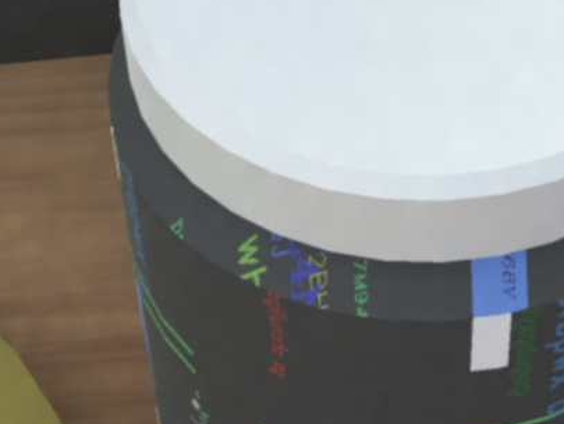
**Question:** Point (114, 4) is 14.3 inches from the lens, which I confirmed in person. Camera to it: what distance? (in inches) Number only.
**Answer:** 14.3

